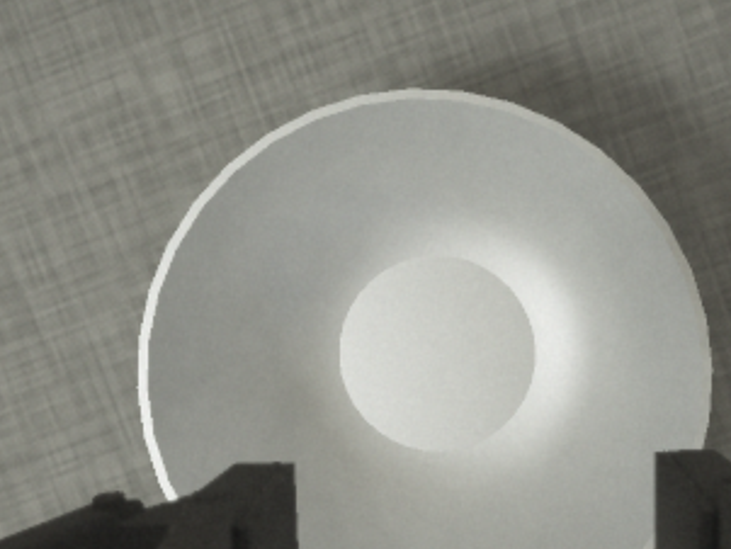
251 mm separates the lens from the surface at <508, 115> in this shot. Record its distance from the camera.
251 mm

